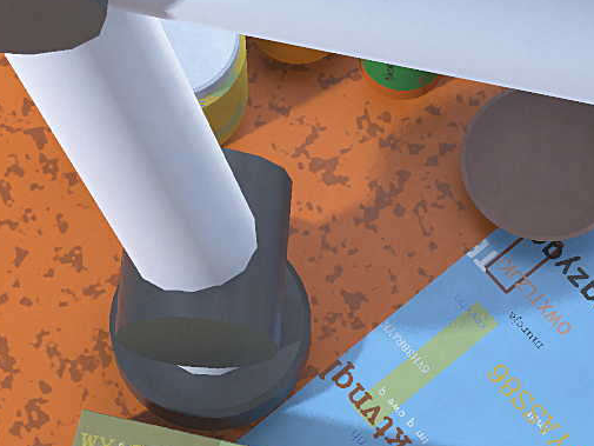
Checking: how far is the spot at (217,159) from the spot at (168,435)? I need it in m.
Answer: 0.25 m
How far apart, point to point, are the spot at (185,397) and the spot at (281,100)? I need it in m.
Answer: 0.21 m
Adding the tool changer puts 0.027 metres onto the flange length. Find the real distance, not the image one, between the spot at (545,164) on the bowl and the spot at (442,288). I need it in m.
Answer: 0.1 m
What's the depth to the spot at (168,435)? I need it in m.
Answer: 1.64 m
